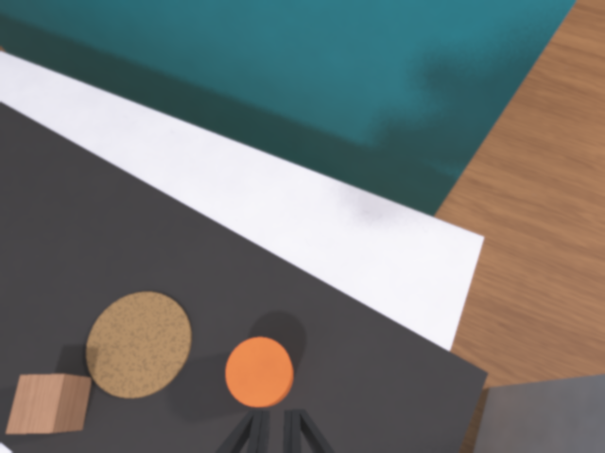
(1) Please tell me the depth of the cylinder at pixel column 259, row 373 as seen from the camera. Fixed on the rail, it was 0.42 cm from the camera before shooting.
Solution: Roughly 29.3 cm. The 0.42 cm figure must have the wrong number or unit.
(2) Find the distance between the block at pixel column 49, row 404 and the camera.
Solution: Depth: 28.8 cm.
